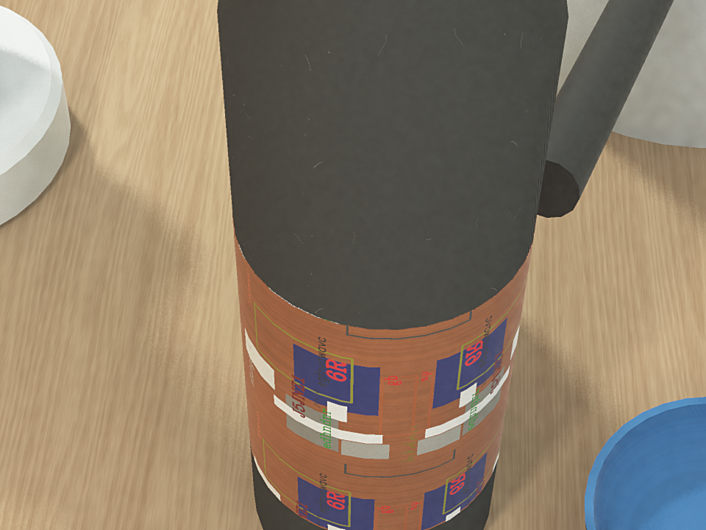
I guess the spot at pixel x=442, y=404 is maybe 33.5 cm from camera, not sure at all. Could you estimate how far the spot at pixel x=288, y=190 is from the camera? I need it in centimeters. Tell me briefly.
37.6 cm, roughly.

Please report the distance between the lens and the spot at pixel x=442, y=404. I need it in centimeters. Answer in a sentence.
It's 44.2 cm away.

